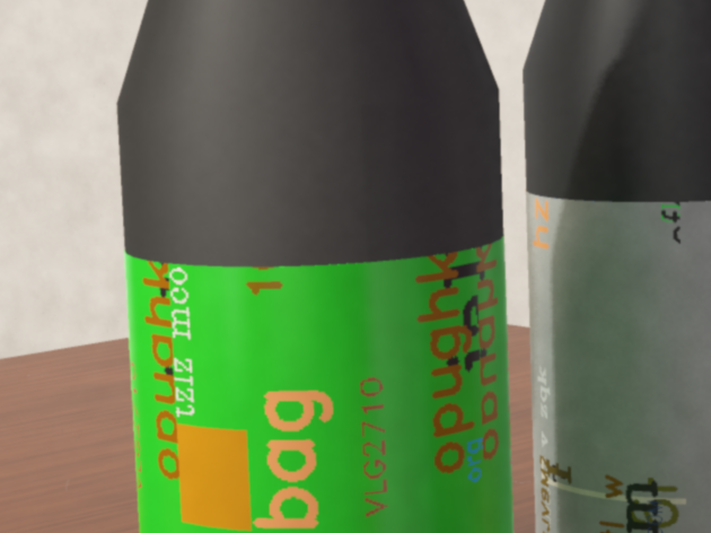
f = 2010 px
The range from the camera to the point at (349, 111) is 287 mm.
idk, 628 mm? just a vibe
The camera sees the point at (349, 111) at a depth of 287 mm.
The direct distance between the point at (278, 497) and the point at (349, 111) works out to 57 mm.
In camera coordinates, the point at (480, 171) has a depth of 302 mm.
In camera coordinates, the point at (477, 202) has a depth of 302 mm.
